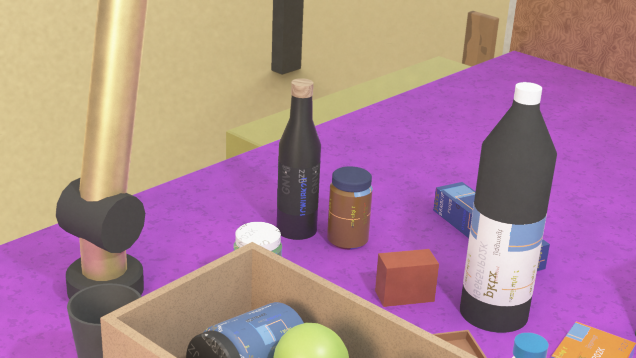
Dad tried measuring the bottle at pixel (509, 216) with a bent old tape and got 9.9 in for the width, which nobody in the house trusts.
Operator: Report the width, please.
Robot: 3.4 in
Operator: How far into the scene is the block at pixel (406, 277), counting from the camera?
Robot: 47 in
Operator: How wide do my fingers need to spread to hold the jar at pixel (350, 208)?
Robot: 2.3 in
